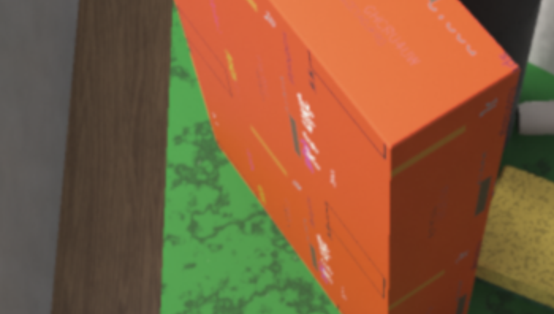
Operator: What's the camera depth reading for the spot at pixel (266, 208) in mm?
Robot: 631 millimeters
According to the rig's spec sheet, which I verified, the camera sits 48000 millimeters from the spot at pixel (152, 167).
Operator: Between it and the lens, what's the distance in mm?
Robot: About 1521 millimeters, going by the photo. Is 48000 millimeters a typo?
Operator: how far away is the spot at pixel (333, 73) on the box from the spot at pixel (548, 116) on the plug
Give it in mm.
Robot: 311 millimeters
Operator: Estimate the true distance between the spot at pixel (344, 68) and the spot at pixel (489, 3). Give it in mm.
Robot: 156 millimeters
